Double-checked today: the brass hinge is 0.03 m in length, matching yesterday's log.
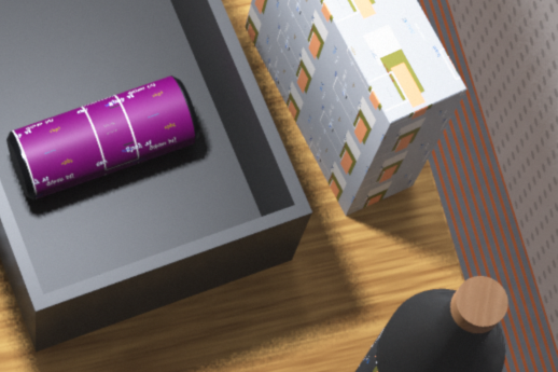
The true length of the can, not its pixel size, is 0.14 m.
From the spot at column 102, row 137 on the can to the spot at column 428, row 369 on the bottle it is 0.32 m.
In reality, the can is 0.05 m wide.
